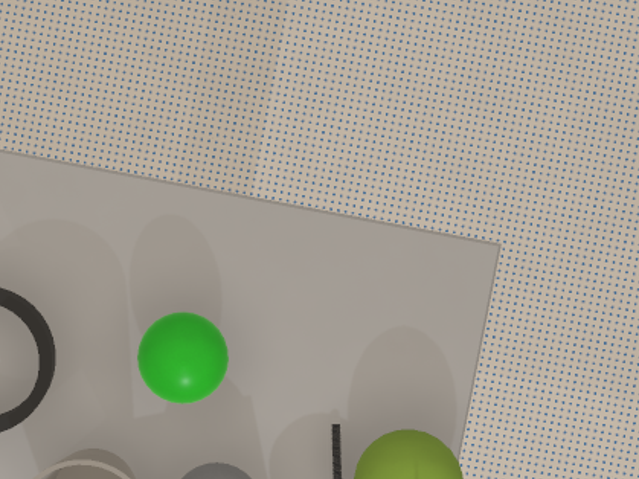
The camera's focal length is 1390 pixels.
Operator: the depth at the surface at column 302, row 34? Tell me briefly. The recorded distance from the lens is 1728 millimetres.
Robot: 1728 millimetres.
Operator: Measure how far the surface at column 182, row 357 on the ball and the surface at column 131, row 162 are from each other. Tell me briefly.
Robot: It comes to 909 millimetres.
